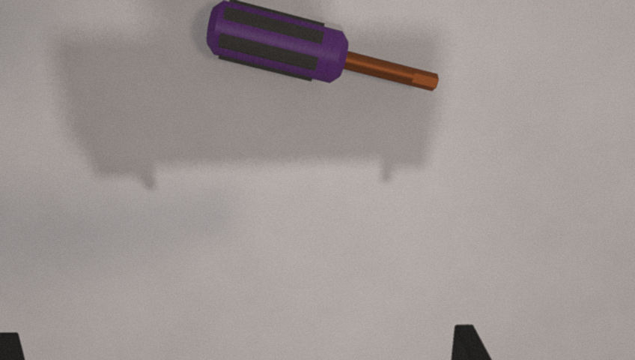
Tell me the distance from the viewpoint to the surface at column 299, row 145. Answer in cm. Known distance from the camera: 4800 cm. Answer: It looks closer to 19.6 cm, so I'd double-check that 4800 cm.
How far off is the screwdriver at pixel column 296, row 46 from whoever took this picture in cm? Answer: 16.4 cm.
